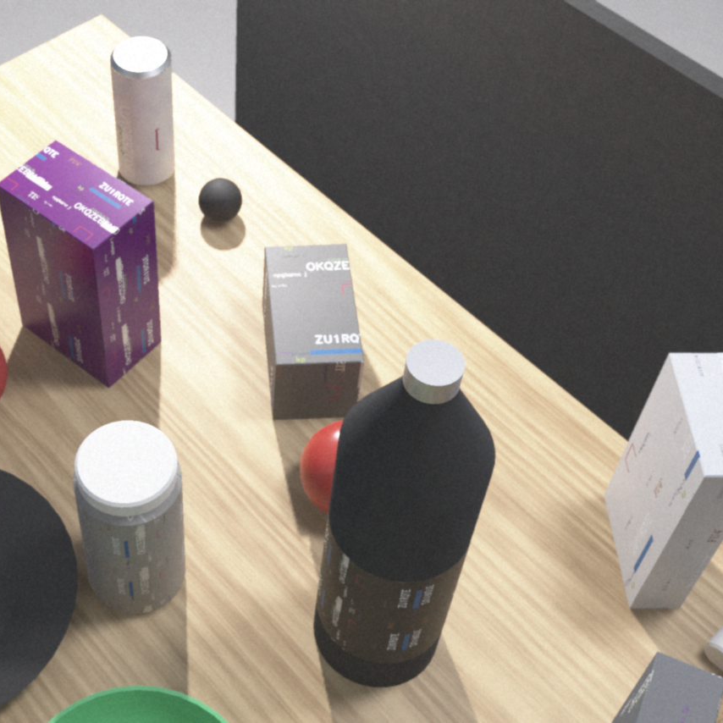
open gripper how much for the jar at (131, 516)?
6.8 cm
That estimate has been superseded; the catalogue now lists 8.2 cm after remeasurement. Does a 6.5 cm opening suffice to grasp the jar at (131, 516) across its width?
no
